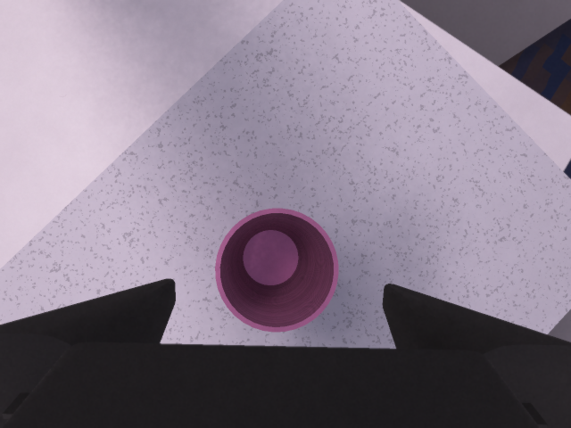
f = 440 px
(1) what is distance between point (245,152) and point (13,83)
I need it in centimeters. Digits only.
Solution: 20.2
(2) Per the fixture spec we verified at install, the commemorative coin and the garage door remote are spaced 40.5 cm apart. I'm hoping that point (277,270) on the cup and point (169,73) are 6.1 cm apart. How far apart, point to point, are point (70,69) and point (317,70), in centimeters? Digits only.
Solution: 21.1
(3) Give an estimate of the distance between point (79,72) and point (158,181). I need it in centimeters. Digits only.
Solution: 11.4
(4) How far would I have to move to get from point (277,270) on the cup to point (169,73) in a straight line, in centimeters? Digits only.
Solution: 19.4
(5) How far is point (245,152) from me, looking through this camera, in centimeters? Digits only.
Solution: 38.4
